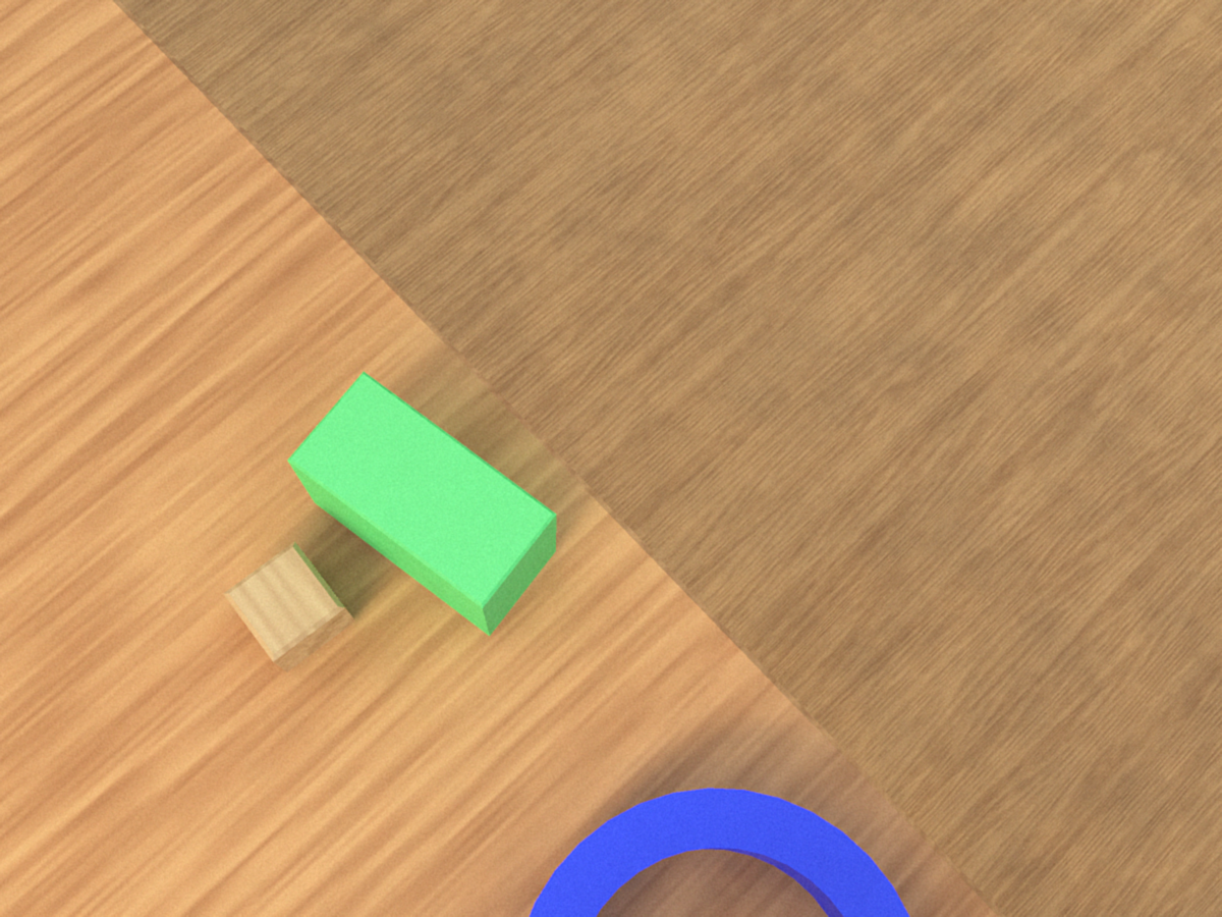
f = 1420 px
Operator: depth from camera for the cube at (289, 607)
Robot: around 0.376 m
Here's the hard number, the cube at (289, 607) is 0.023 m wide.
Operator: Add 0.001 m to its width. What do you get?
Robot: 0.024 m
